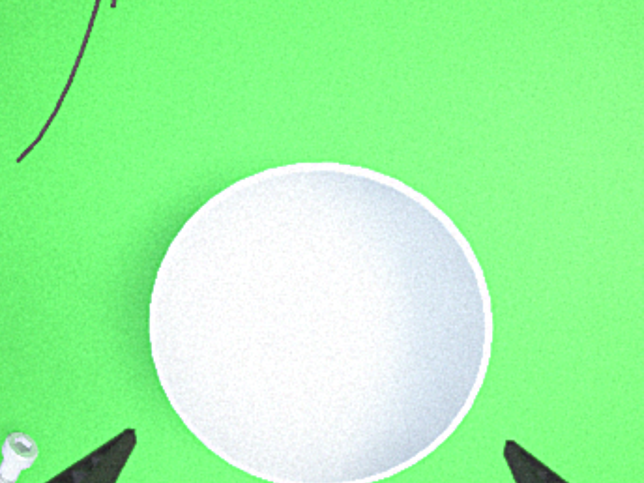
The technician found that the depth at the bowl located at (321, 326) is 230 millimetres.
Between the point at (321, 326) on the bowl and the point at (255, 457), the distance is 70 millimetres.
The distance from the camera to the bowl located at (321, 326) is 230 millimetres.
